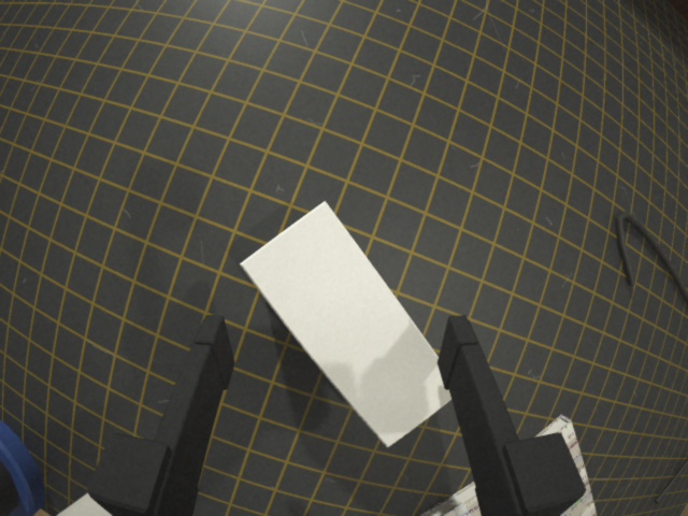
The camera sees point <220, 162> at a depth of 17.8 cm.
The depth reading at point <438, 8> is 19.3 cm.
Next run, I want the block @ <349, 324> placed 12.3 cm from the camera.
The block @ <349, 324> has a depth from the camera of 13.5 cm.
